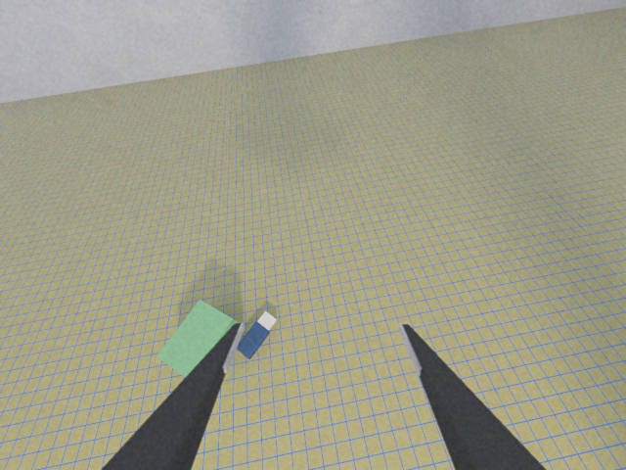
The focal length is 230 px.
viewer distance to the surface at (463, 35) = 656 millimeters
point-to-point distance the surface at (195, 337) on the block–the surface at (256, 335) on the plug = 60 millimeters
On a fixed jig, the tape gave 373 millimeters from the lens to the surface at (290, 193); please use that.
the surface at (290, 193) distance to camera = 373 millimeters
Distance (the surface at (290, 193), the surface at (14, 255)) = 420 millimeters
